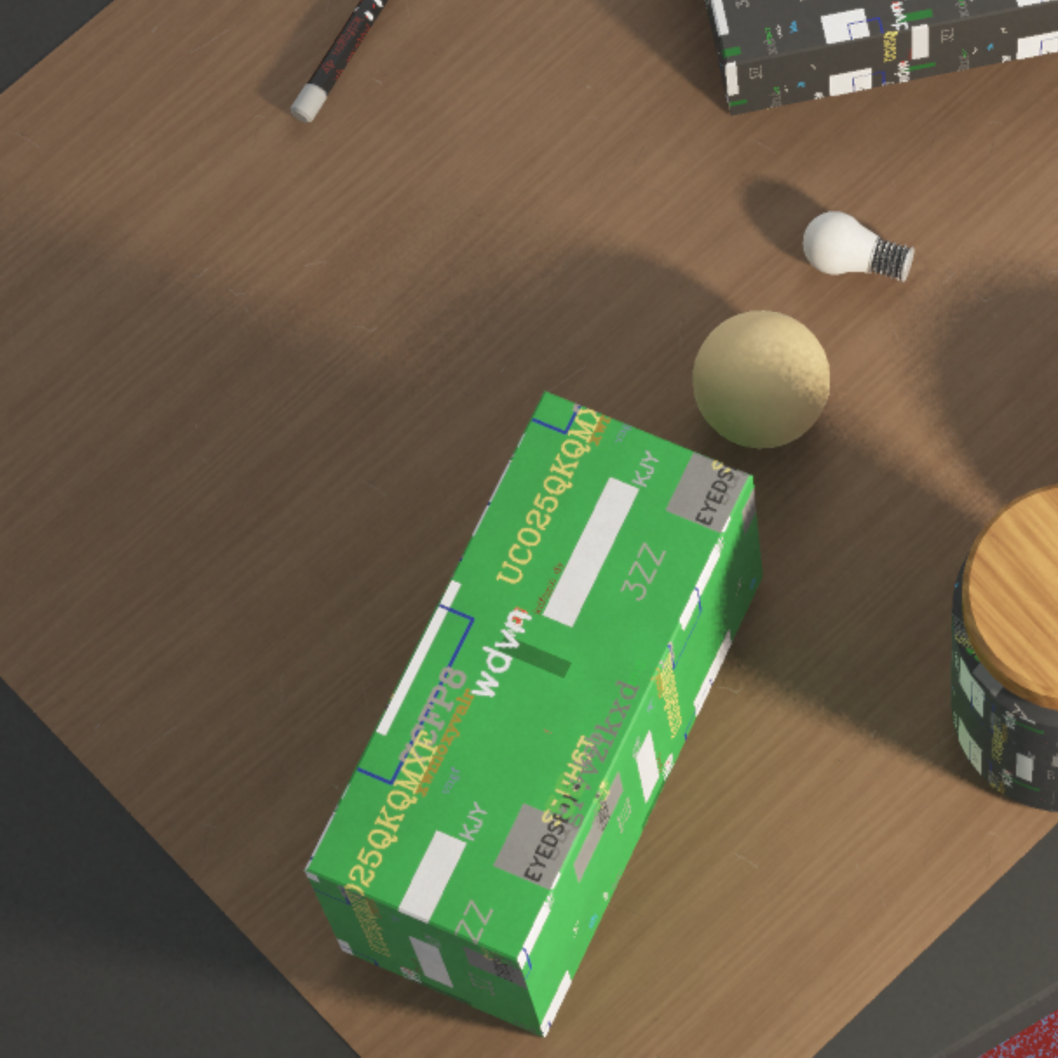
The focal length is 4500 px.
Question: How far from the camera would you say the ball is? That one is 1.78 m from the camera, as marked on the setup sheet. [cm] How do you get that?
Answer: Depth ≈ 178.0 cm (as stated)
There's nothing to calculate: the depth is 178.0 cm.
